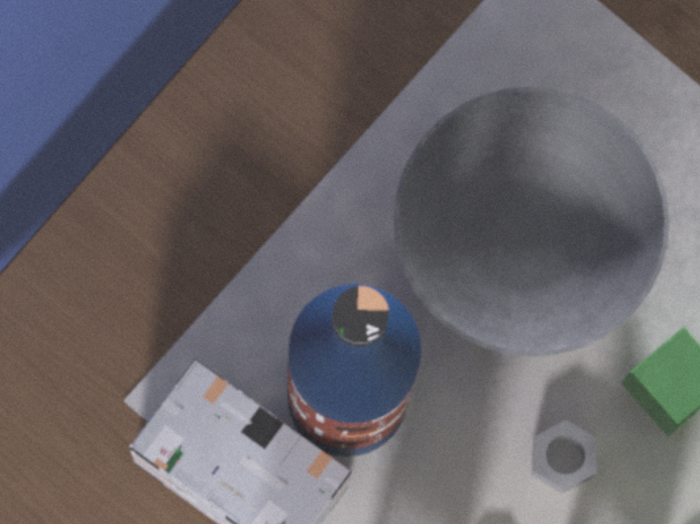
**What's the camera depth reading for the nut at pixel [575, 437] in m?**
1.9 metres.

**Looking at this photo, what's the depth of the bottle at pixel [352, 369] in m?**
1.7 metres.

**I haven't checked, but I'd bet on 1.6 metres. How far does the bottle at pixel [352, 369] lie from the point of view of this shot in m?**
1.7 metres.

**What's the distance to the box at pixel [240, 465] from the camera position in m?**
1.8 metres.

